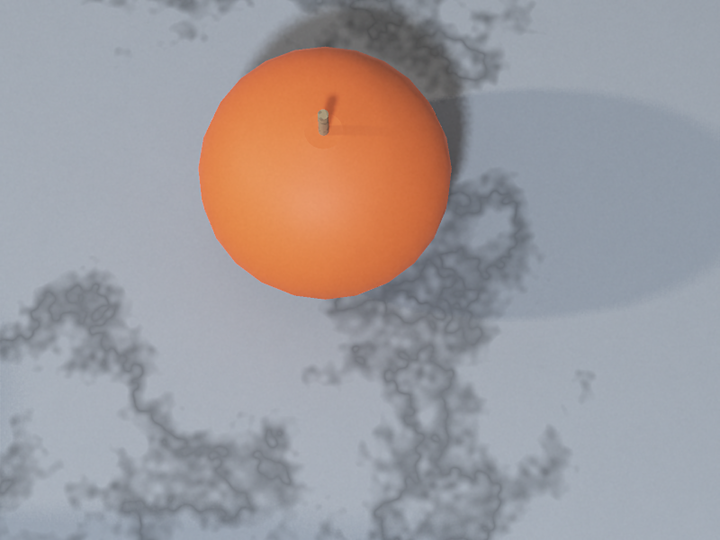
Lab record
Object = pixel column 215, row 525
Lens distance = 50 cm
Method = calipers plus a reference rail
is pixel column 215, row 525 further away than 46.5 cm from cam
yes

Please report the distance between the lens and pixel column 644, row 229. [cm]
53 cm

